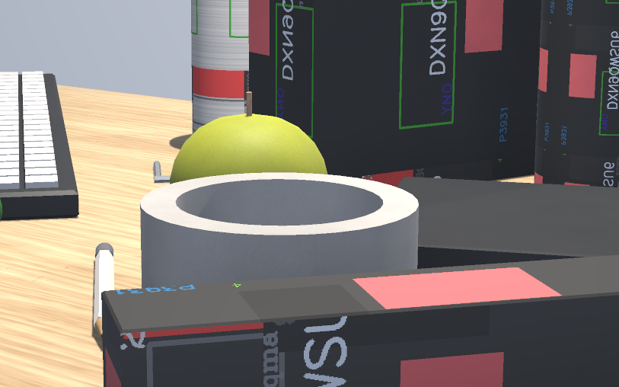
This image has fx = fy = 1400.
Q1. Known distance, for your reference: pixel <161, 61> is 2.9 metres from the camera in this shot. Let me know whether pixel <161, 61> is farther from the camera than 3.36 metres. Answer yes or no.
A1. no

